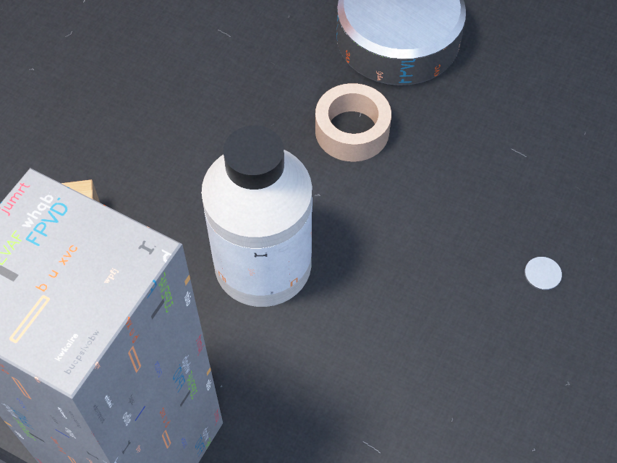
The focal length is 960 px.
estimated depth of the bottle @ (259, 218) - 48.7 cm
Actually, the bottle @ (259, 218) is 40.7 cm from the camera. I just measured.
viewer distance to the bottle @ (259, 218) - 40.7 cm
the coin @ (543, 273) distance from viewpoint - 47.7 cm
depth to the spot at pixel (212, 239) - 43.7 cm
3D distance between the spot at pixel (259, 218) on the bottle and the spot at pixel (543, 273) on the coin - 15.6 cm
